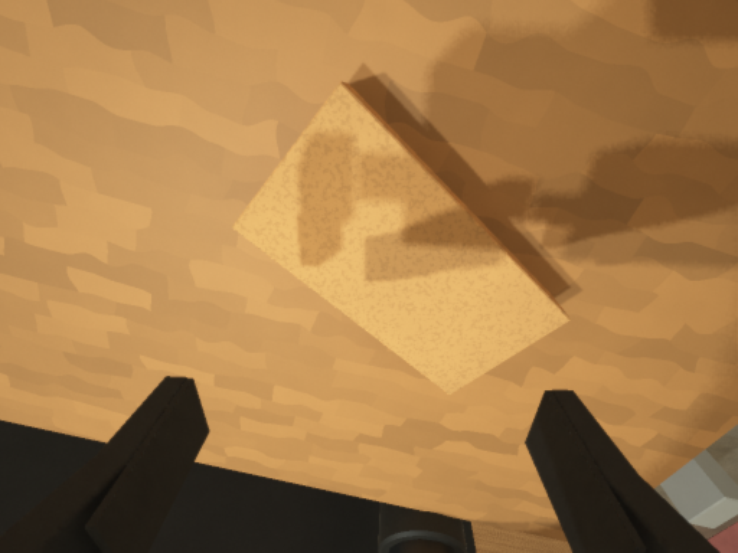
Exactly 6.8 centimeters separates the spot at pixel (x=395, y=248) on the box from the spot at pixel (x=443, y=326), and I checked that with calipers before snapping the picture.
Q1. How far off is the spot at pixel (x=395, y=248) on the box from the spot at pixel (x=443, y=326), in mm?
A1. 68

